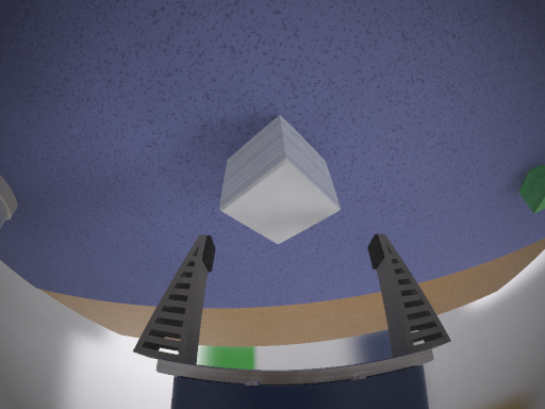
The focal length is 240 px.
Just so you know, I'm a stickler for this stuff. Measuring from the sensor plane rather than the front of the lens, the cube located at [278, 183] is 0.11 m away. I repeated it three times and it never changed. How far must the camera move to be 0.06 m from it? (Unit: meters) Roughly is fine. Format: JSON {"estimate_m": 0.05}
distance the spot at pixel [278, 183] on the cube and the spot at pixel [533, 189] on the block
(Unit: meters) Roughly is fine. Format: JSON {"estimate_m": 0.31}
